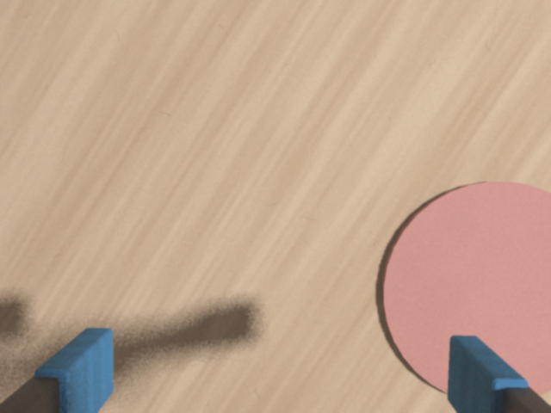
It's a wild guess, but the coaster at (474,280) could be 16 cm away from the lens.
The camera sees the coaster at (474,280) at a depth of 20.6 cm.
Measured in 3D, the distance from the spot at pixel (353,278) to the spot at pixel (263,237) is 4.1 cm.
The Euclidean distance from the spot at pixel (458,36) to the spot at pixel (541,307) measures 11.6 cm.
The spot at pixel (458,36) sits 20.5 cm from the camera.
